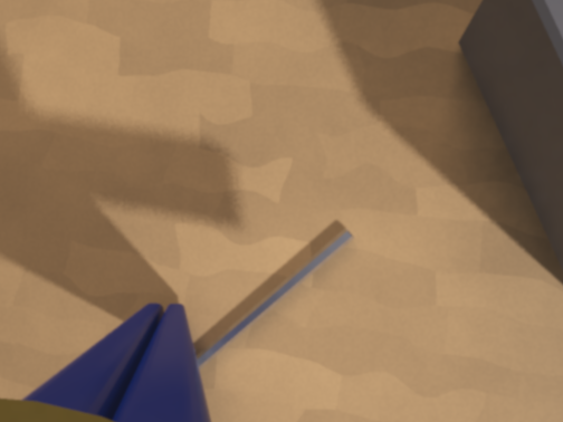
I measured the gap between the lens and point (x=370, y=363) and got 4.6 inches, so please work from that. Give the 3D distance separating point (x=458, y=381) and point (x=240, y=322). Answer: 2 inches
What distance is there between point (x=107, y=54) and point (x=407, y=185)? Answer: 3.2 inches
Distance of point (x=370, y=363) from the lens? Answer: 4.6 inches
